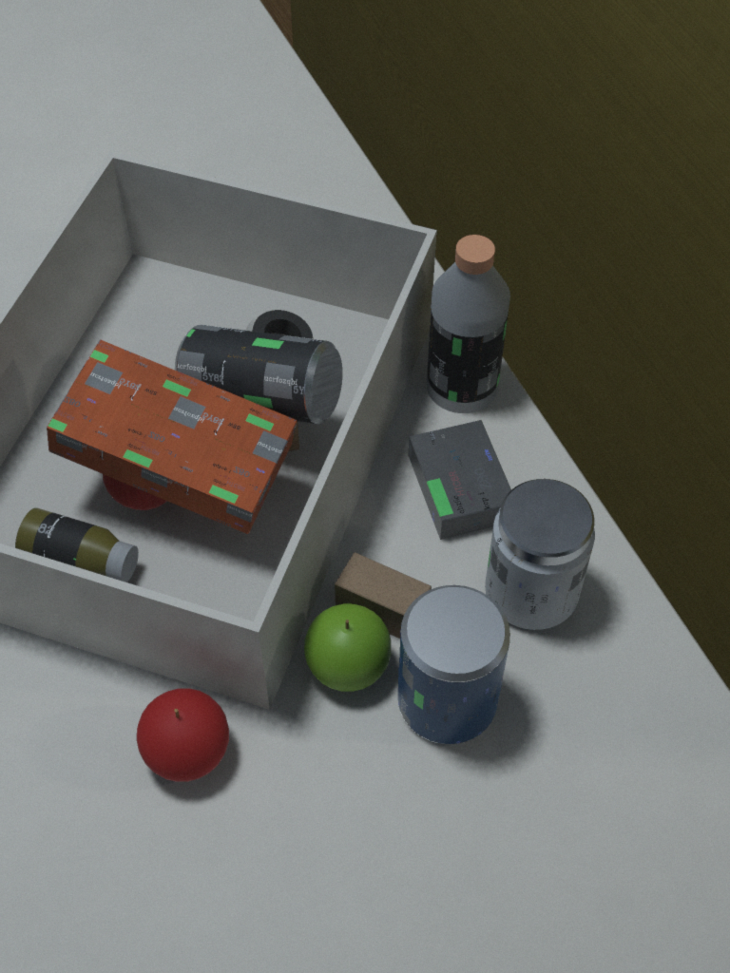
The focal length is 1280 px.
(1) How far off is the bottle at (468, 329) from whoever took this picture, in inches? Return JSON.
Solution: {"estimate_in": 40.2}
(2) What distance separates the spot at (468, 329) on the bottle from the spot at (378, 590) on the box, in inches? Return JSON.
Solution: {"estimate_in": 8.8}
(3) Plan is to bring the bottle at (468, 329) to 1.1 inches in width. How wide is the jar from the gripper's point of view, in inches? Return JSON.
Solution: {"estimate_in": 2.8}
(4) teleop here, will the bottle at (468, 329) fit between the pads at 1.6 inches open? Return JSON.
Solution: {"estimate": false}
